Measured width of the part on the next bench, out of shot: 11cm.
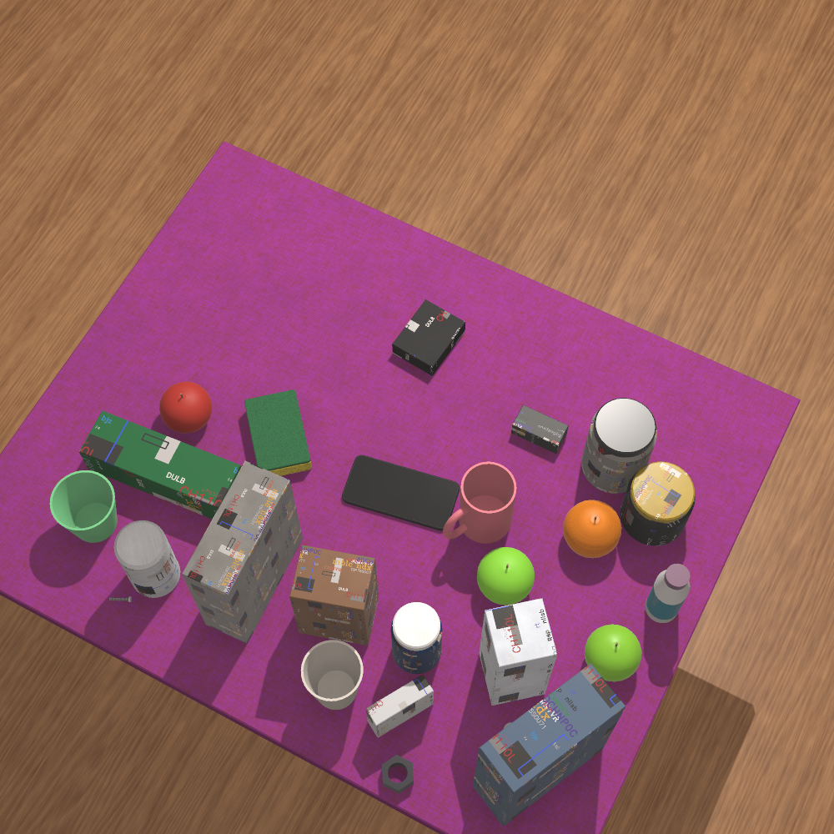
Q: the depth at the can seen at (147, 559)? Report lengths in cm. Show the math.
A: Actual span ≈ 6.3 cm
Edge pixels: (124, 571), (170, 547)
Apparent span = sqrt((170 - 124)^2 + (571 - 547)^2) = 52 px
Focal length ≈ 1420 px
Distance from the camera = focal length * actual span / apparent span = 1420 * 6.3 / 52 = 172.0 cm
